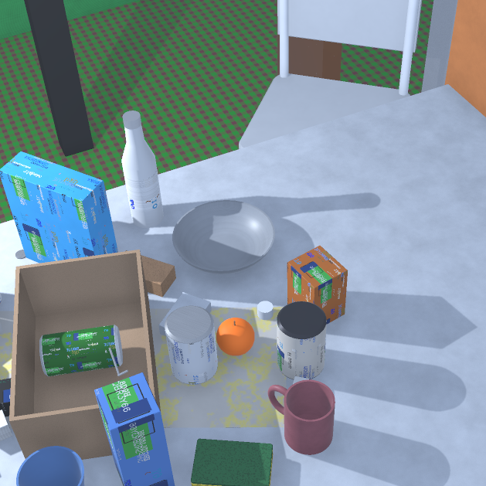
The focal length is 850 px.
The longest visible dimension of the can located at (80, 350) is 0.12 metres.
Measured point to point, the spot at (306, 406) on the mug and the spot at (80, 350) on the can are 0.36 metres apart.
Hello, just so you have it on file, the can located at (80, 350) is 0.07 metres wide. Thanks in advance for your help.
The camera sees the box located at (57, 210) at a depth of 1.49 metres.
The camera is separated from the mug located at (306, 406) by 1.35 metres.
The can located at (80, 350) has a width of 0.07 metres.
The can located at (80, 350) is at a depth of 1.41 metres.
